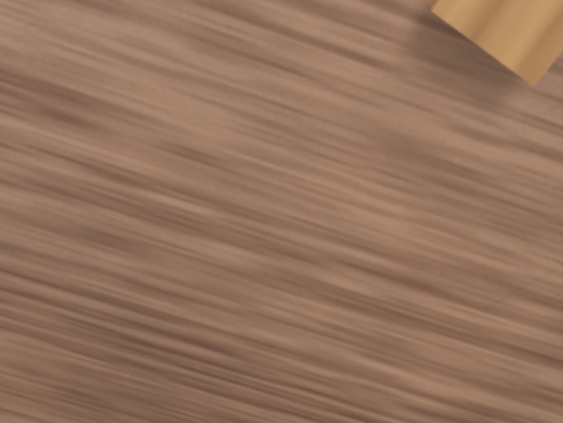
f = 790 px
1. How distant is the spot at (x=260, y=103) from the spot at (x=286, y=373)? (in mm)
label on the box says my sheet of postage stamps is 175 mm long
approx. 70 mm
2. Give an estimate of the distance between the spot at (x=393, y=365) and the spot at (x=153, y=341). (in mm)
approx. 61 mm
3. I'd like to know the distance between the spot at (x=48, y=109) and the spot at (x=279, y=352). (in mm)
approx. 79 mm
